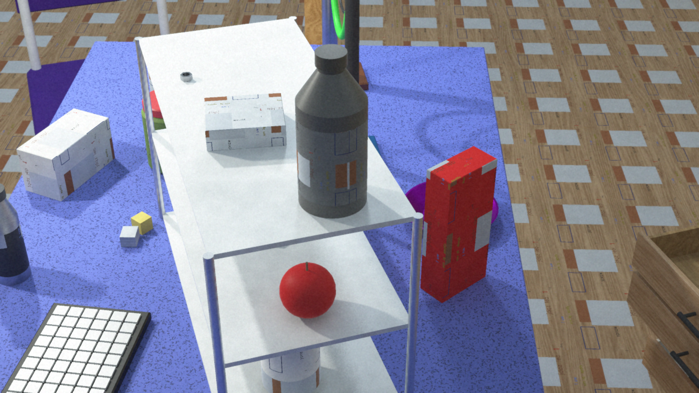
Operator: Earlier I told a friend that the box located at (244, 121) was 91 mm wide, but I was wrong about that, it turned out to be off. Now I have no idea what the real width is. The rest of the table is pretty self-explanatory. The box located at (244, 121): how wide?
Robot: About 86 mm
